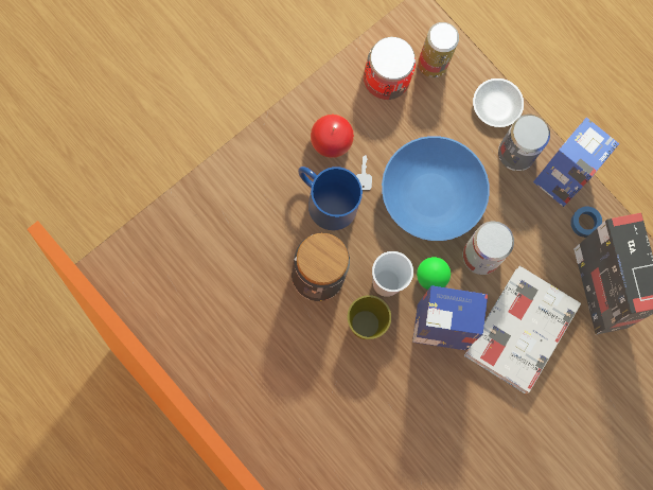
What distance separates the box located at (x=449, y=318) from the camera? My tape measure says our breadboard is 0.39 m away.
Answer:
Roughly 2.09 m
